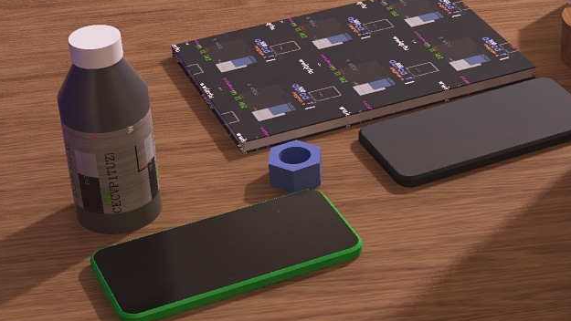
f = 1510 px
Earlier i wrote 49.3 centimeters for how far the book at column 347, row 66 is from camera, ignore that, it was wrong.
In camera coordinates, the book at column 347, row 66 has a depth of 106.4 centimeters.
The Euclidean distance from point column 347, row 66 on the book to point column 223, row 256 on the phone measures 23.2 centimeters.
